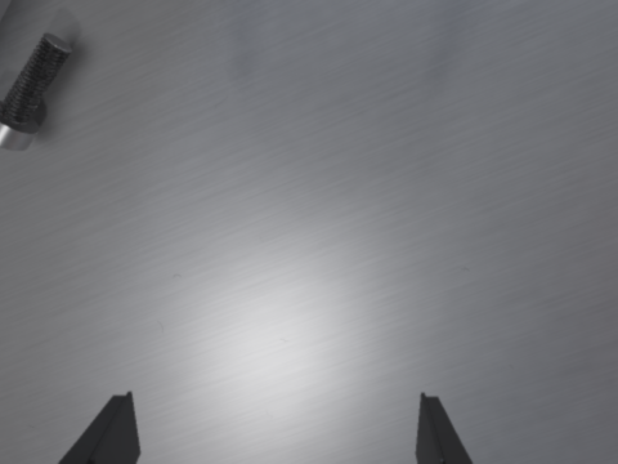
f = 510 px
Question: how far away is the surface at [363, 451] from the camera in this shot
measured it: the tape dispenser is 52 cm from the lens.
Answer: about 25 cm

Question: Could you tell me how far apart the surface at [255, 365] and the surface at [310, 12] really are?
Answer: about 15.2 cm

